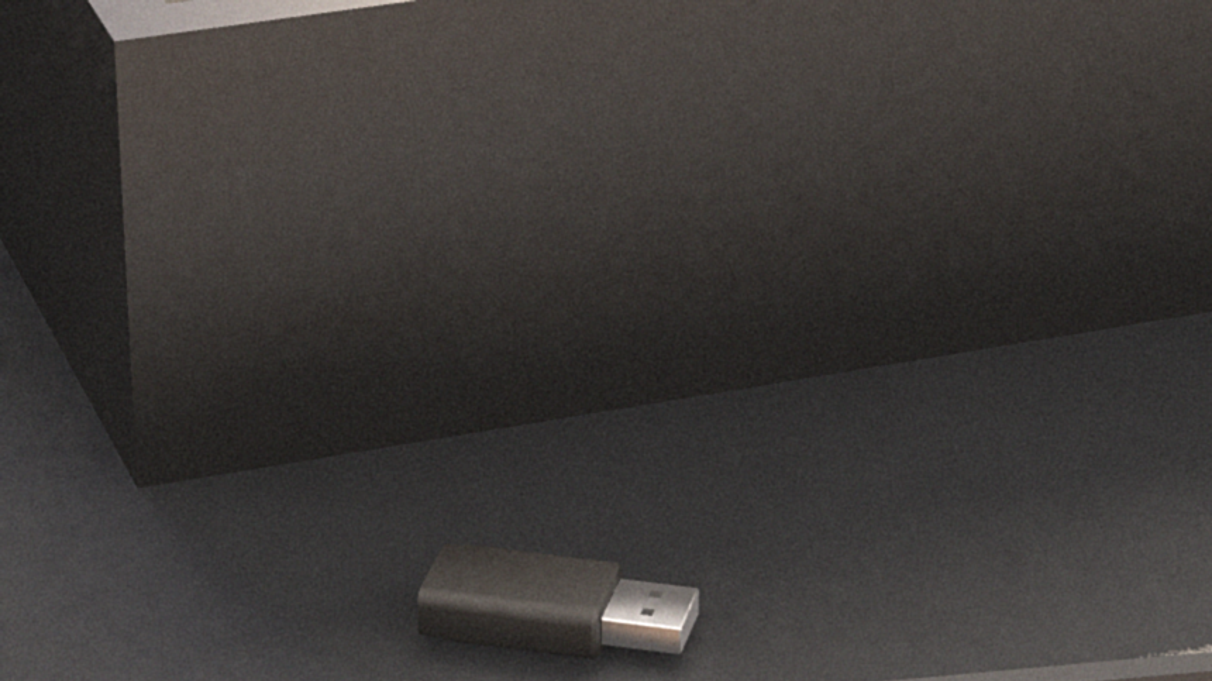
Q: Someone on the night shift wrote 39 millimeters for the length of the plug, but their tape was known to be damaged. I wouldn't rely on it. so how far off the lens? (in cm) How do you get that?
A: Real size ≈ 4.0 cm
Opposite edges: (420, 587), (693, 622)
Size in the image = √((693 - 420)² + (622 - 587)²) = 275 px
Focal length ≈ 4960 px
Distance from the camera = focal length × real size / size in the image = 4960 × 4.0 / 275 = 72.1 cm
